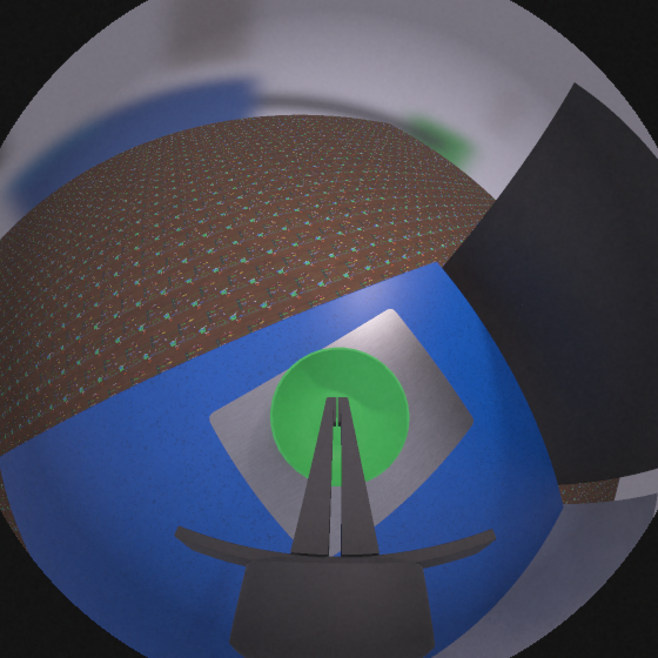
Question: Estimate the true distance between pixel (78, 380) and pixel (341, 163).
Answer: About 2964 mm.

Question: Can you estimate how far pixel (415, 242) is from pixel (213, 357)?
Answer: Just about 1781 mm.

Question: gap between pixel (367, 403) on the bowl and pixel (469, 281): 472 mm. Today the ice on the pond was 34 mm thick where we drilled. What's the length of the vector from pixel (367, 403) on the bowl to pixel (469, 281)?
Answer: Using the given value, 472 mm.

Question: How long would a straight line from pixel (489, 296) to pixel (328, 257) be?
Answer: It comes to 1063 mm.

